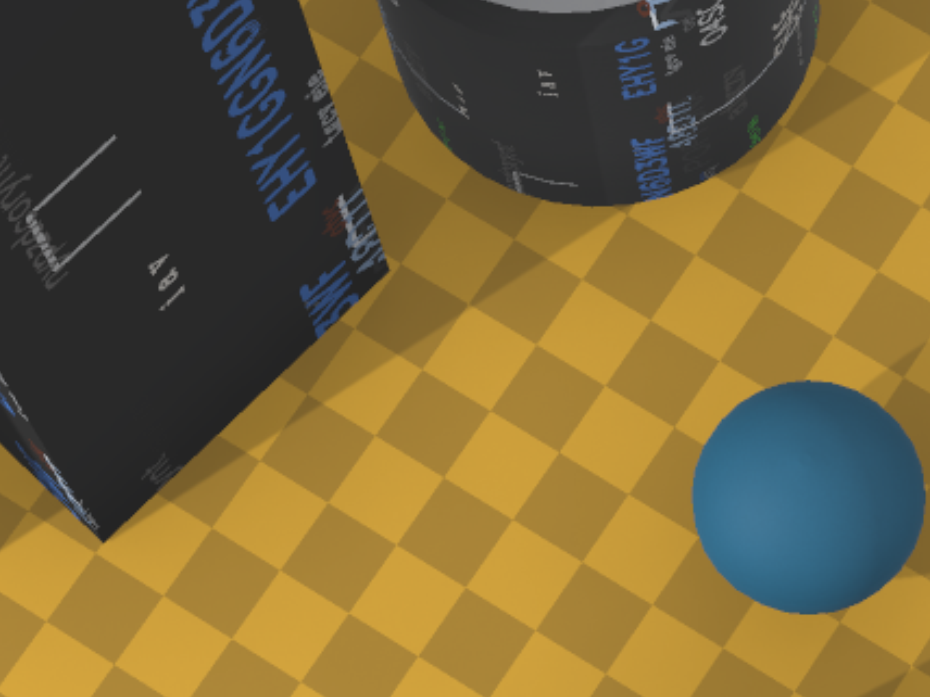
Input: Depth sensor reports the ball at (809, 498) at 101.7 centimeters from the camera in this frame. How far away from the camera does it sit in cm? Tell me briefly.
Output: From what you told me, 101.7 centimeters.
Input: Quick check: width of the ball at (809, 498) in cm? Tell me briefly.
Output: 5.6 centimeters wide.
